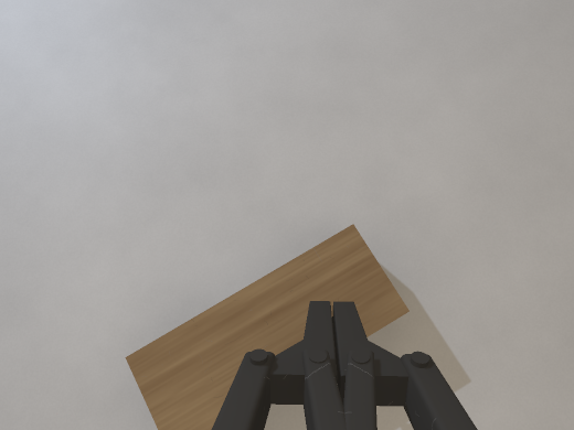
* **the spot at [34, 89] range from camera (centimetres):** 21.1
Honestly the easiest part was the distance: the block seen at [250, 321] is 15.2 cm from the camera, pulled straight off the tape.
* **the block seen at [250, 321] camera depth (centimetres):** 15.2
